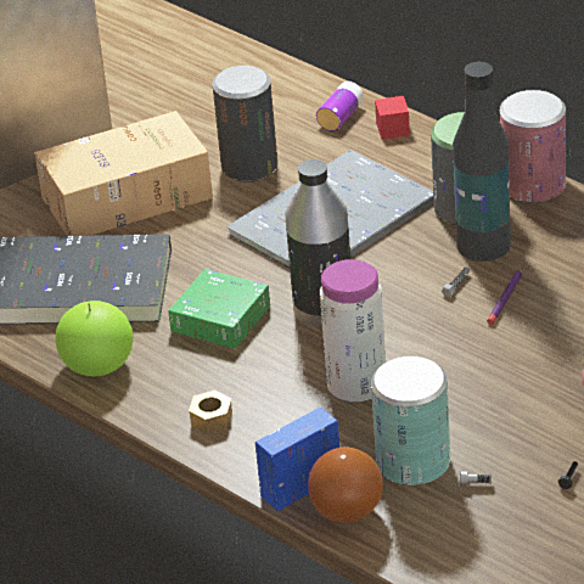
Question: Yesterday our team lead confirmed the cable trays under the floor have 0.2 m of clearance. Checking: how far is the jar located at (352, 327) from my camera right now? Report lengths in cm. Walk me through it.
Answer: True span ≈ 15.1 cm
Edges: (348, 259), (358, 401)
Apparent span = sqrt((358 - 348)^2 + (401 - 259)^2) = 142 px
Focal length ≈ 2460 px
Depth = focal length * true span / apparent span = 2460 * 15.1 / 142 = 261.6 cm
